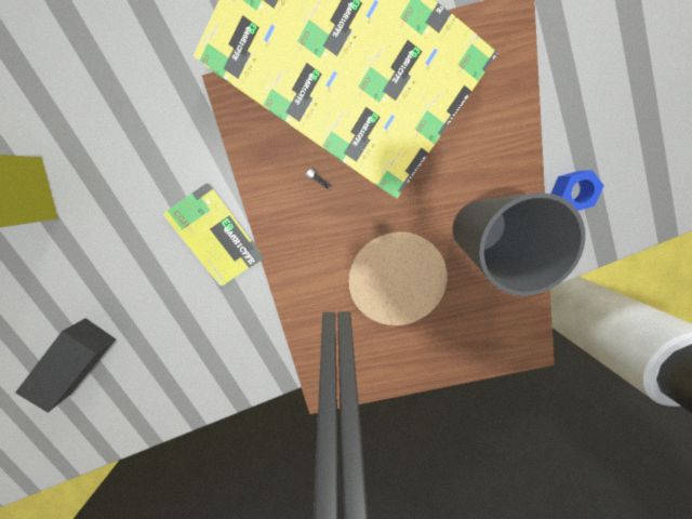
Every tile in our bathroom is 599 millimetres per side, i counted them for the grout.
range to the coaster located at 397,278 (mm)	298
